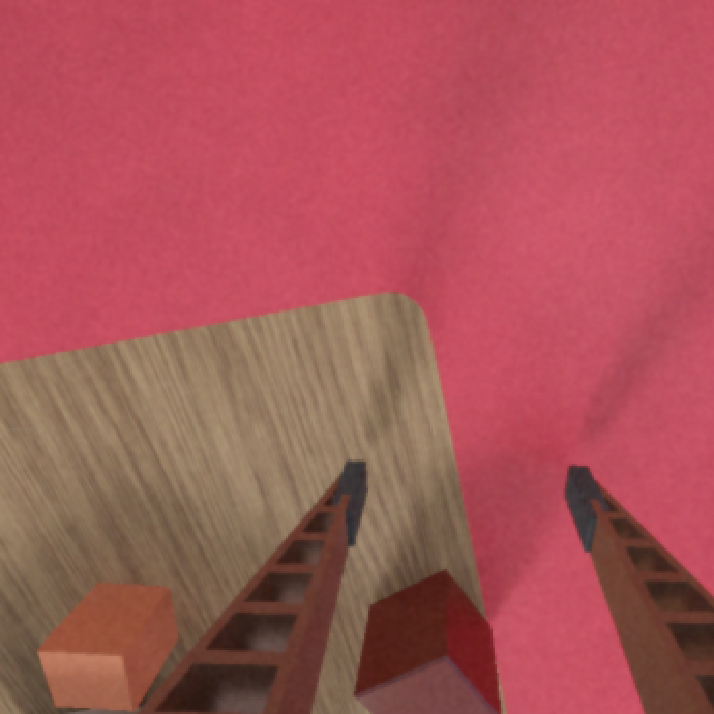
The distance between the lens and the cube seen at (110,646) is 18 cm.
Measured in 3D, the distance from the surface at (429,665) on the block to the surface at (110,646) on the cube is 12 cm.
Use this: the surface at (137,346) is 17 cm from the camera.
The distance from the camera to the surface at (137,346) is 17 cm.
